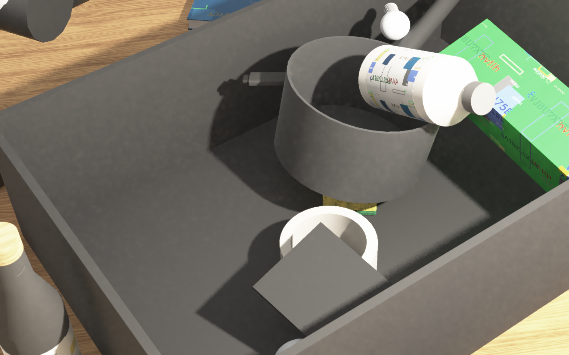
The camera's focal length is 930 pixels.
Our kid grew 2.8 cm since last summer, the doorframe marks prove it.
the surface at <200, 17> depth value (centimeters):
126.5
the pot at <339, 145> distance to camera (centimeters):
91.6
